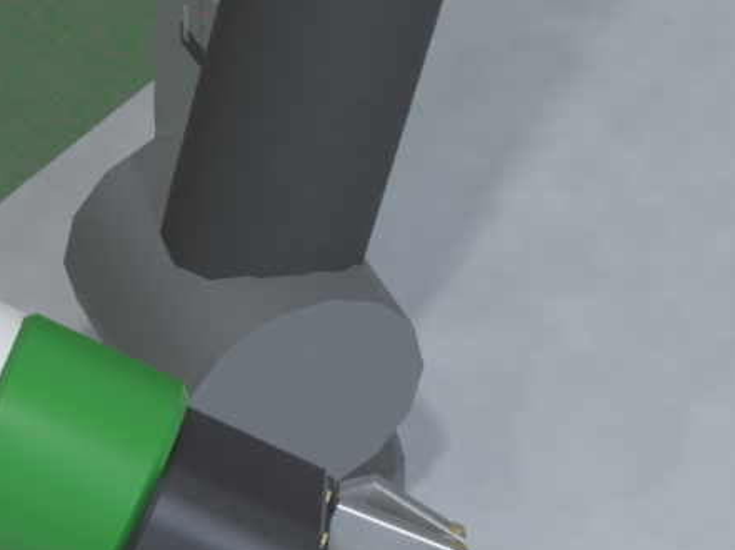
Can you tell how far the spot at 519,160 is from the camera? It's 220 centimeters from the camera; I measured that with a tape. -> The stated value is 220 centimeters.
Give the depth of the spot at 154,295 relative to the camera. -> 181.7 centimeters.
